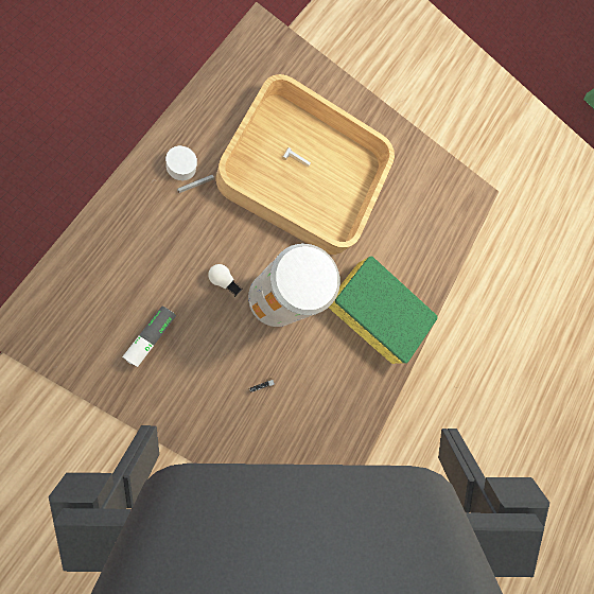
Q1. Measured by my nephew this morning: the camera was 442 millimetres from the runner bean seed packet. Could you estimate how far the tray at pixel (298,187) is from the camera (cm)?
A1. It's 53.7 cm away.

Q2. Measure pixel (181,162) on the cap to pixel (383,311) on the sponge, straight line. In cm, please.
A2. It comes to 28.2 cm.

